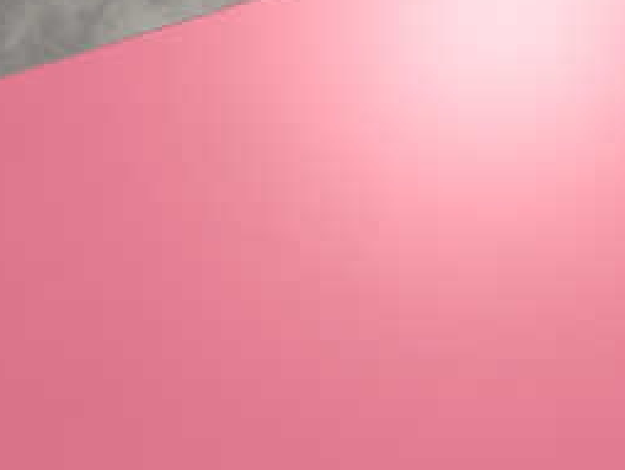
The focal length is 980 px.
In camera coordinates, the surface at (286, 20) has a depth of 0.215 m.
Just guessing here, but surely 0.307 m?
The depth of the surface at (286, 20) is 0.215 m.
